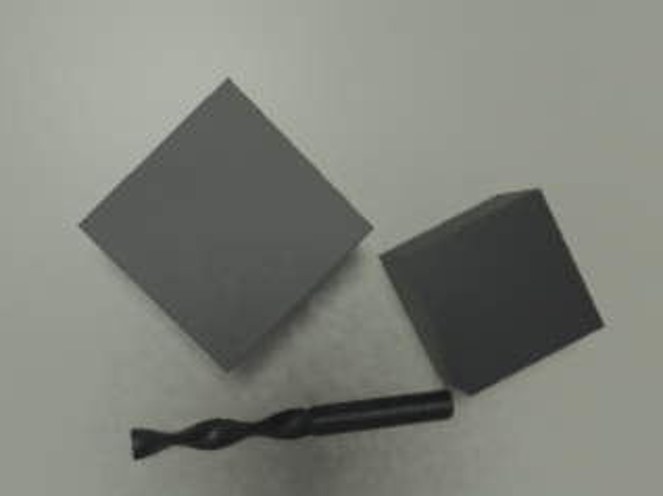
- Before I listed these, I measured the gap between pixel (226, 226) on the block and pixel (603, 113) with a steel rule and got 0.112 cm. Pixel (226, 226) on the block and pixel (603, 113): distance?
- 0.112 cm can't be right. It looks like about 0.112m.
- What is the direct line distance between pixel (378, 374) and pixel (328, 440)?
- Around 0.022m.
